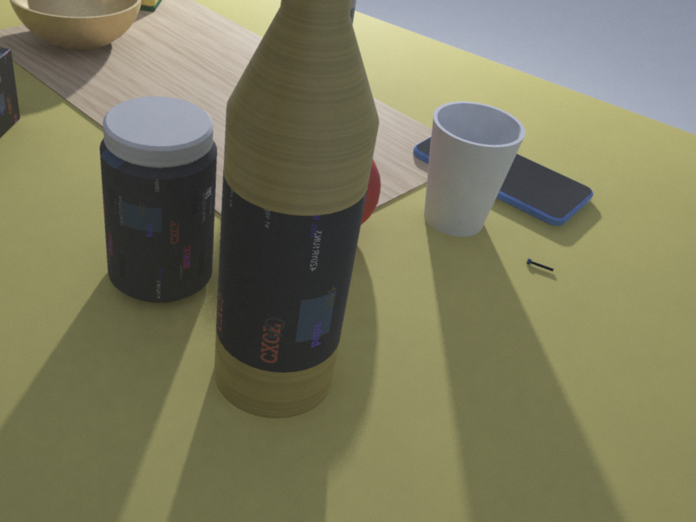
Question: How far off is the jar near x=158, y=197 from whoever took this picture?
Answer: Seen from the camera, the jar near x=158, y=197 lies at a depth of 47.4 cm.

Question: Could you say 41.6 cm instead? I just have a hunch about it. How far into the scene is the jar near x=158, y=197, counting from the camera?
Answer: Measured from the camera, the jar near x=158, y=197 is 47.4 cm away.

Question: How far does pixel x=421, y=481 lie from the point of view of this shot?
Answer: The camera is separated from pixel x=421, y=481 by 44.9 cm.

